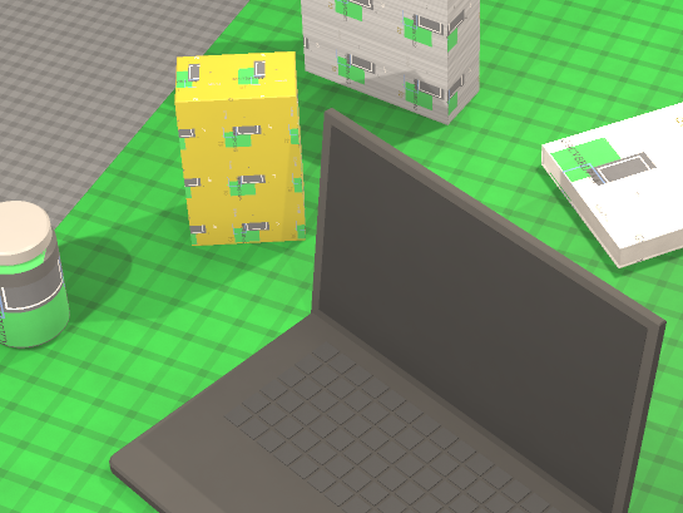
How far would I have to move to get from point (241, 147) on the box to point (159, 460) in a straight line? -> ~0.28 m
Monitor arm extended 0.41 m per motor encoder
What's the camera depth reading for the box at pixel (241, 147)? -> 1.66 m from the camera.
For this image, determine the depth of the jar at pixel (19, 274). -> Roughly 1.59 m.
